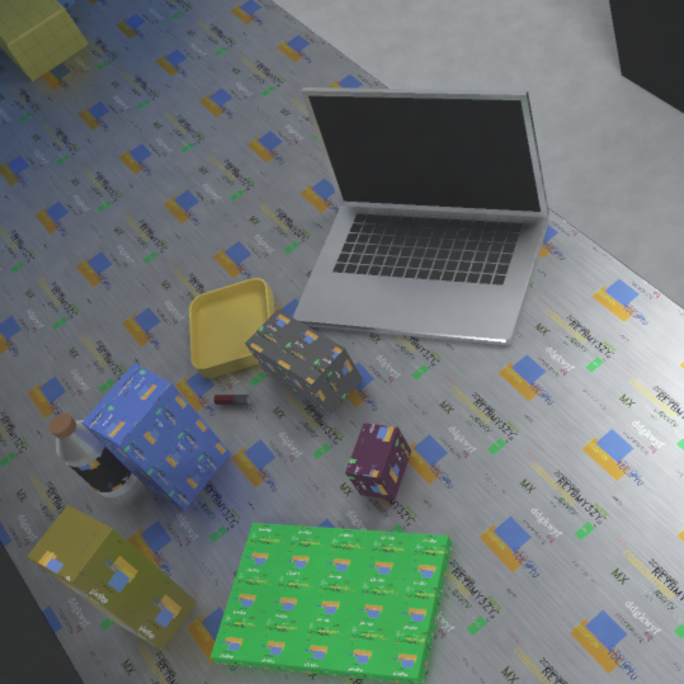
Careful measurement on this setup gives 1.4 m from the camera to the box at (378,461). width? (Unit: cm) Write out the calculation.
Distance = 140.0 cm (as stated)
Endpoints: (353, 452), (404, 470)
Size in pixels = √((404 - 353)² + (470 - 452)²) = 54 px
Focal length ≈ 1110 px
Actual size = distance × size in pixels / focal length = 140.0 × 54 / 1110 = 6.8 cm
